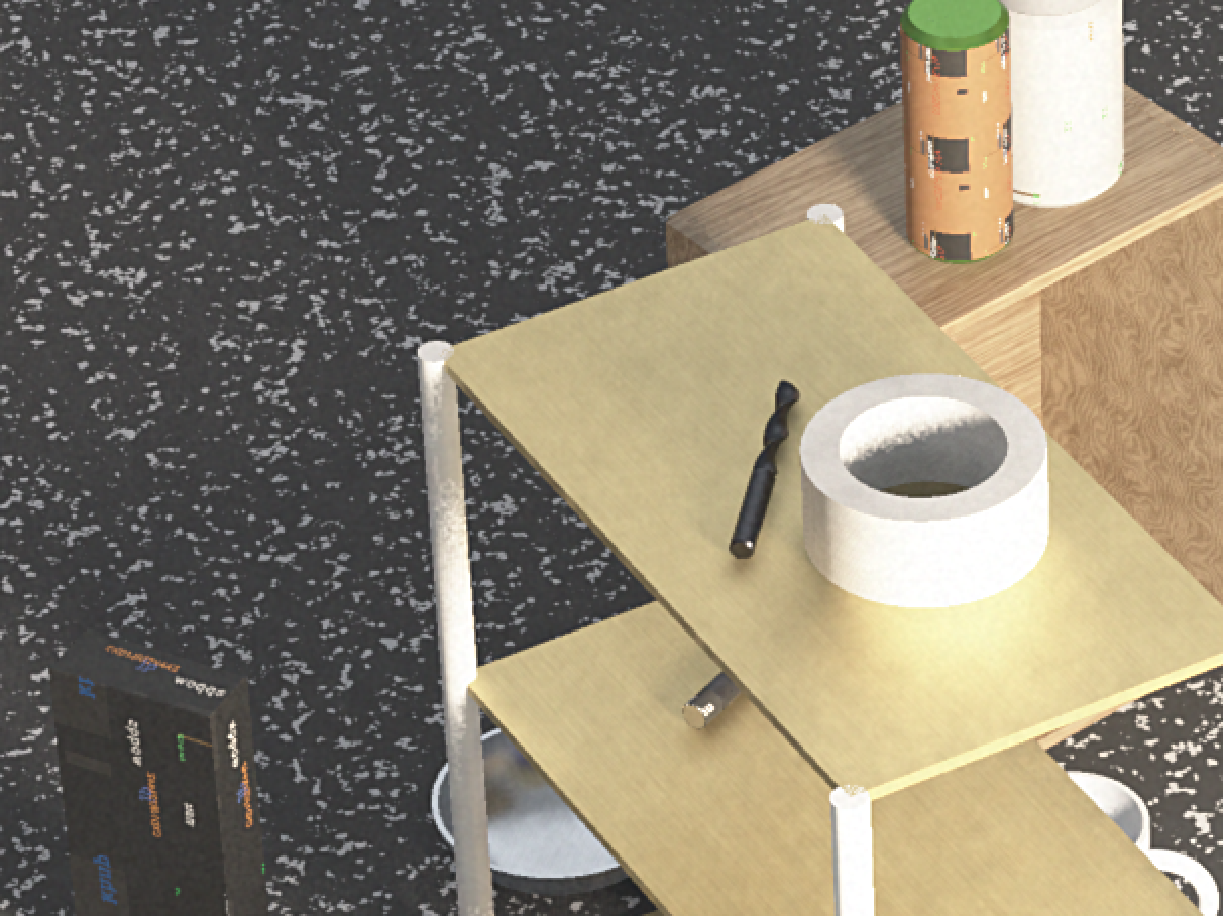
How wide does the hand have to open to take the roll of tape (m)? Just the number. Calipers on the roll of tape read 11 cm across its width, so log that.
0.11
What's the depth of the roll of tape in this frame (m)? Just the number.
3.75
